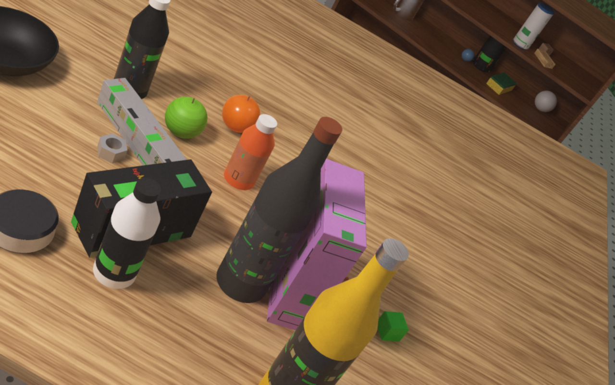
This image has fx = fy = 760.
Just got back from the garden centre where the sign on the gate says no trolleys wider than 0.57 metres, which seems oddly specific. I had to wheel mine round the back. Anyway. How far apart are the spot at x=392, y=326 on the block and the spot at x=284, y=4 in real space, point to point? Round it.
It comes to 0.88 metres.

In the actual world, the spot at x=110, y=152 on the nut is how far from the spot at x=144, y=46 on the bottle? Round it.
Straight line: 0.18 metres.

